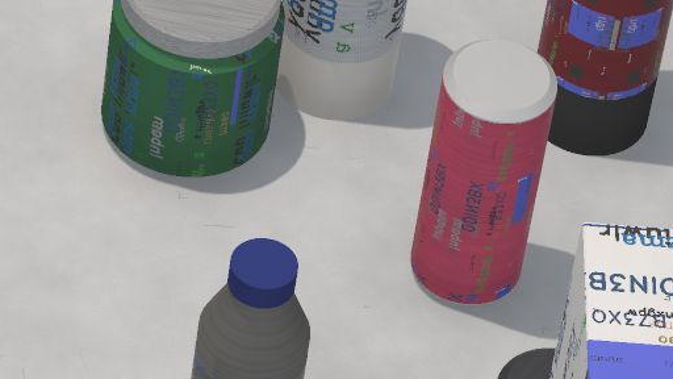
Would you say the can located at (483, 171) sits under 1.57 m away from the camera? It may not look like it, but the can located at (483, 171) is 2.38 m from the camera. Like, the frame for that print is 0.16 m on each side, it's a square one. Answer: no
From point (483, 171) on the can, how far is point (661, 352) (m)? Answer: 0.35 m
